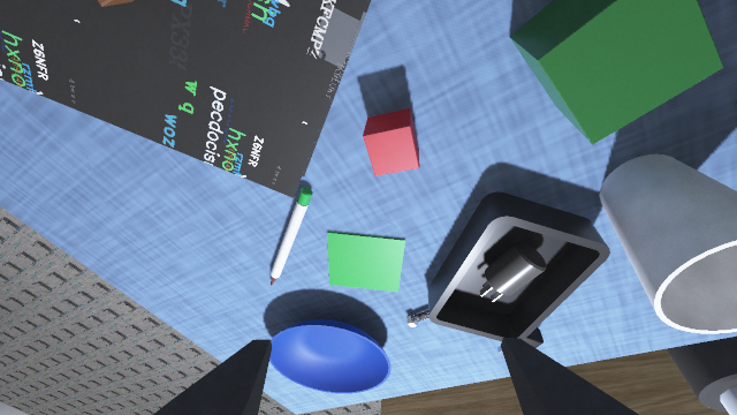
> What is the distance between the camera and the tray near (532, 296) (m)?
0.323 m.
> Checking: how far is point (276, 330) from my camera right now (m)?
0.419 m.
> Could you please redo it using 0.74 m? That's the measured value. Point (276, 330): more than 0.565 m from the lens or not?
Yes.
